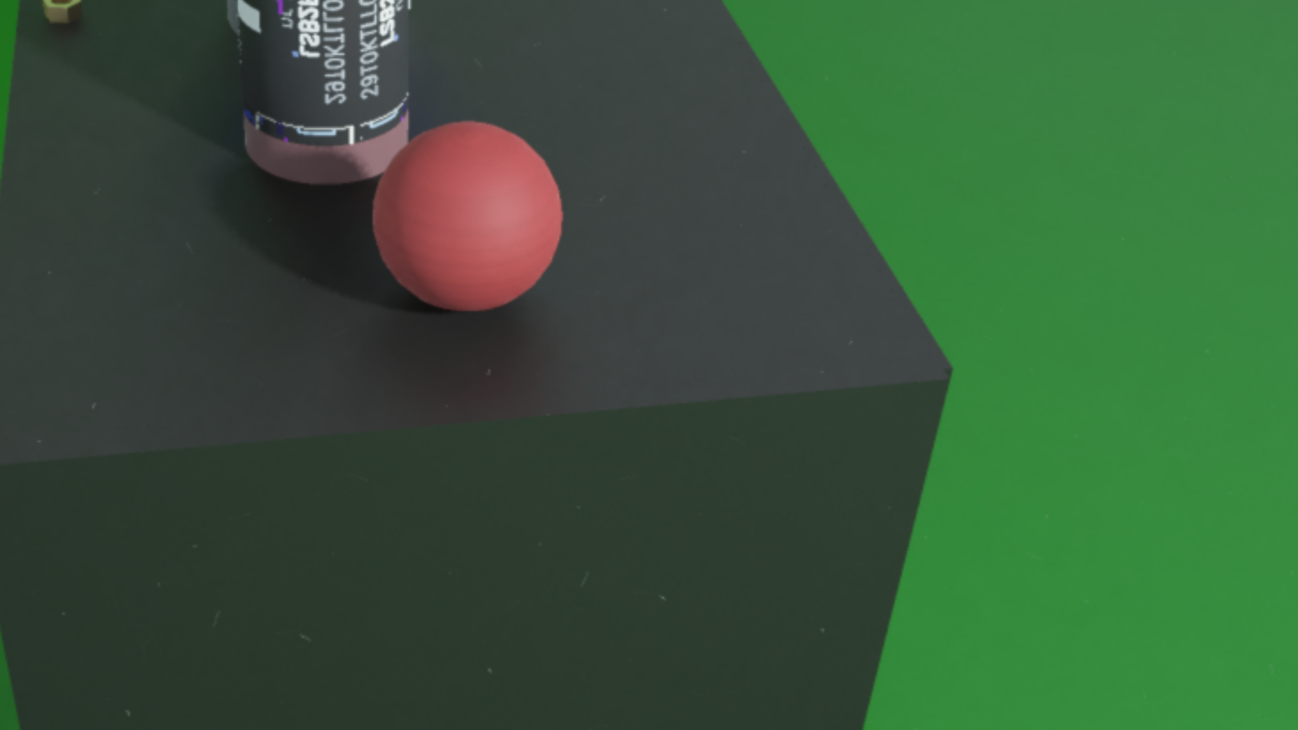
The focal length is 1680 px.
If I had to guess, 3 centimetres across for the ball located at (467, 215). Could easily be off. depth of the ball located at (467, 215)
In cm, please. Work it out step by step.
Real size ≈ 5.5 cm
Endpoints: (373, 216), (560, 216)
Size in pixels = 560 - 373 = 187 px
Depth = focal length * real size / size in pixels = 1680 * 5.5 / 187 = 49.4 cm
